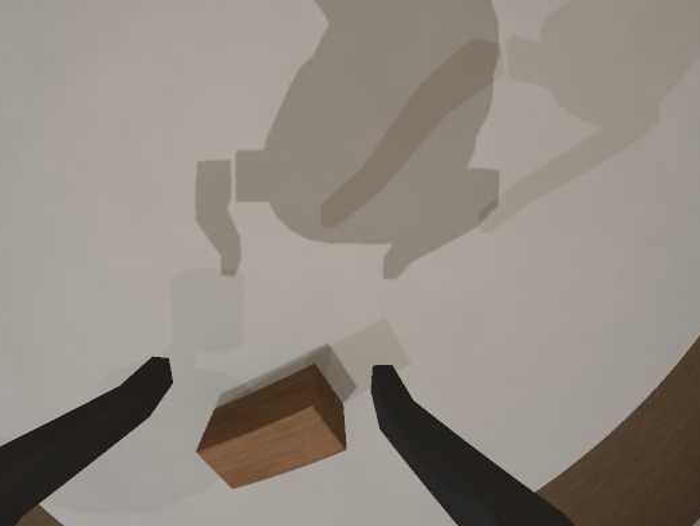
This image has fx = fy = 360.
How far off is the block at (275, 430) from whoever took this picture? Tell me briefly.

Around 0.14 meters.

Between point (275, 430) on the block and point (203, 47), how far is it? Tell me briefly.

Around 0.174 meters.

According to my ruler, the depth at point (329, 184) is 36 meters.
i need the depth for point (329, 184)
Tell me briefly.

That 36 meters doesn't fit this picture. I'd estimate 0.154 meters.

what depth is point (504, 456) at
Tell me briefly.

0.203 meters.

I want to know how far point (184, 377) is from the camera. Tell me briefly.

Point (184, 377) sits about 0.172 meters away.

